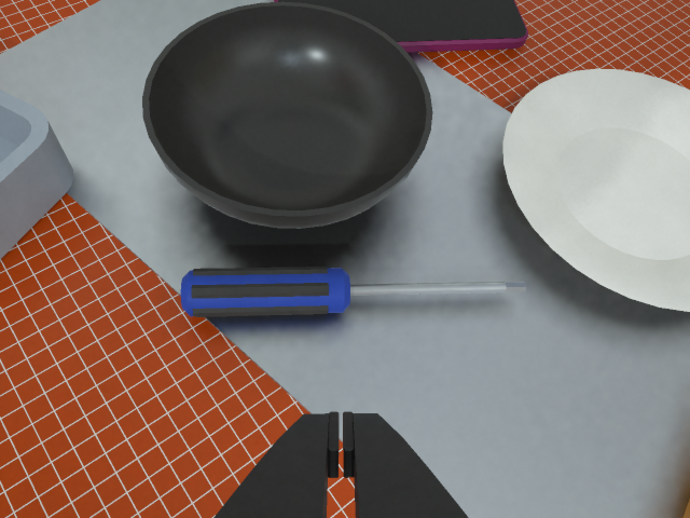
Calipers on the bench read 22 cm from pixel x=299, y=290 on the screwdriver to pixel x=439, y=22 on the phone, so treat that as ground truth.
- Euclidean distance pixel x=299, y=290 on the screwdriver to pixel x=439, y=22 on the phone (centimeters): 22
